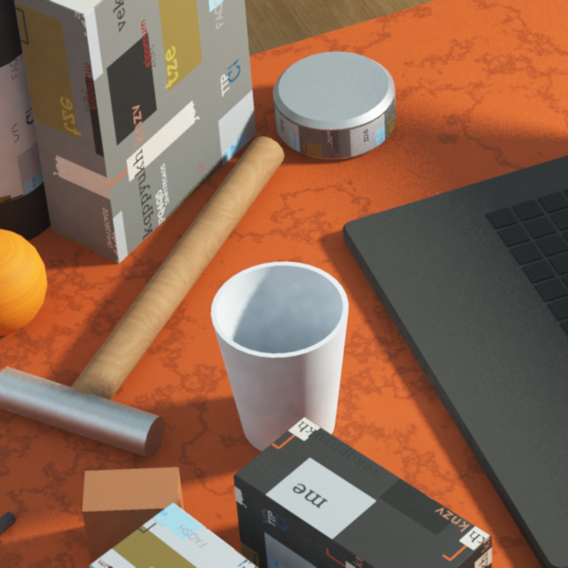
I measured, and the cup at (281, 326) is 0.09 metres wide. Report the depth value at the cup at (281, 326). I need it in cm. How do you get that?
Real size ≈ 9.0 cm (your figure)
Edges: (226, 366), (344, 337)
Size in the image = √((344 - 226)² + (366 - 337)²) = 122 px
Focal length ≈ 2490 px
Depth = focal length × real size / size in the image = 2490 × 9.0 / 122 = 183.7 cm
